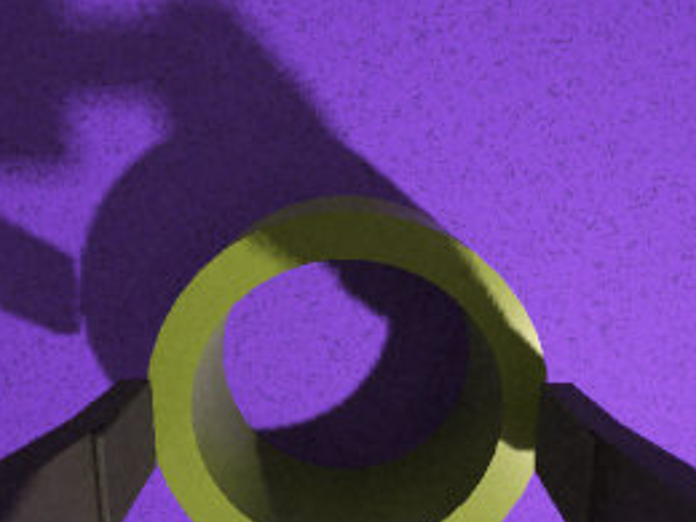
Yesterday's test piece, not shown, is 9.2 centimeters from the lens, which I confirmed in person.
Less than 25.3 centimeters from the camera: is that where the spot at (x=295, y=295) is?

Yep.

